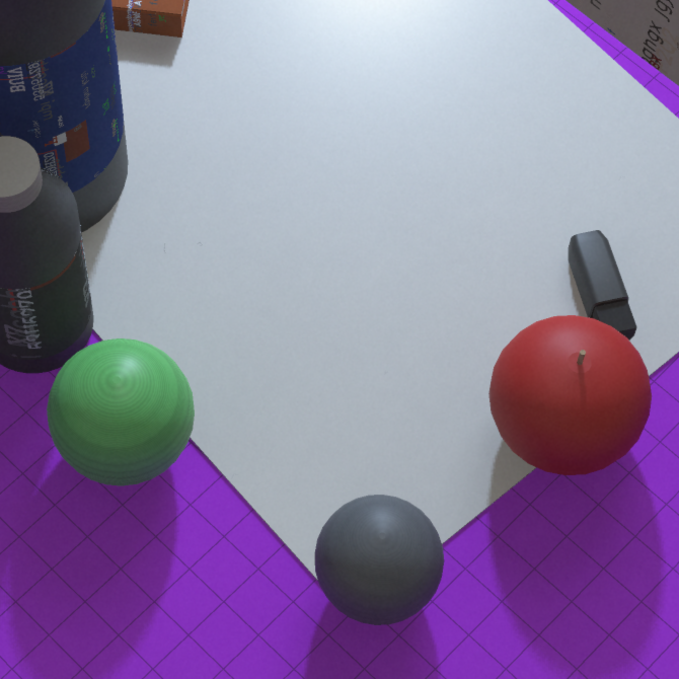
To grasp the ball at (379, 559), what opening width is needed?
Maybe 5.5 cm.
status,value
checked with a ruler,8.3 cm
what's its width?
8.3 cm wide.
